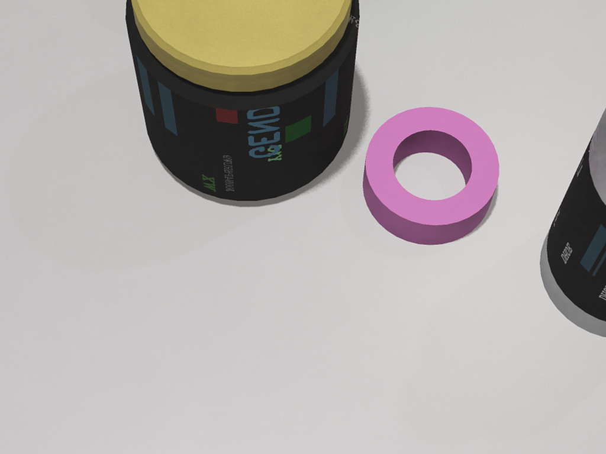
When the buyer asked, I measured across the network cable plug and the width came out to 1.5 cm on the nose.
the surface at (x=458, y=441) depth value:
47 cm.
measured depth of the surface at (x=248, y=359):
49 cm.
